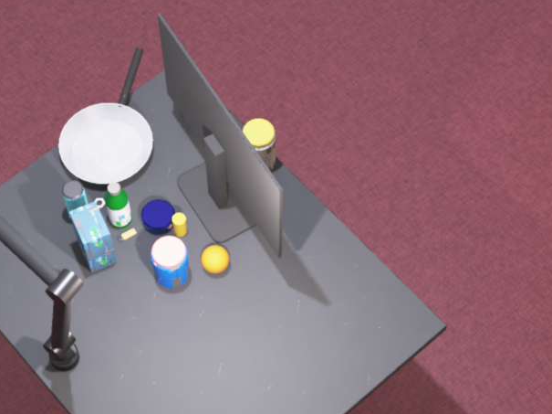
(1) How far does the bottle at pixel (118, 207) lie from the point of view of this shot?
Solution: 10.3 feet
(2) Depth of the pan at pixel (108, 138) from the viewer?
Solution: 11 feet
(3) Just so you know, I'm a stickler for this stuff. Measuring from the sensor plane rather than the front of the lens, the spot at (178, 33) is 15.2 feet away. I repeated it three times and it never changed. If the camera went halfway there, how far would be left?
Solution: 7.6 feet
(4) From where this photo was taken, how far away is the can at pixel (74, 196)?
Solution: 10.4 feet
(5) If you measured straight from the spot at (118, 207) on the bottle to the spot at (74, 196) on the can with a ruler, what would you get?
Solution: 0.4 feet
